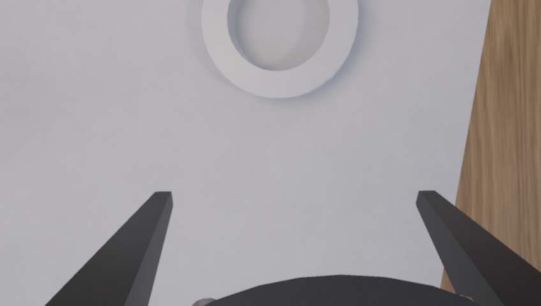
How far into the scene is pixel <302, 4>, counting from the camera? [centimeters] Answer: 30.9
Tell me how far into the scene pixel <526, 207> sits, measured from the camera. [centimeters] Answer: 30.3
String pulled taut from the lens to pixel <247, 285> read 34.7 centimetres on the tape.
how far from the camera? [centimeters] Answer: 34.7
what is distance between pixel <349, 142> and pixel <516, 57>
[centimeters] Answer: 13.5
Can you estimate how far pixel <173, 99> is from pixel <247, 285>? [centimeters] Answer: 17.3
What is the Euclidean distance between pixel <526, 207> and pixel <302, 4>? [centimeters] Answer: 23.1
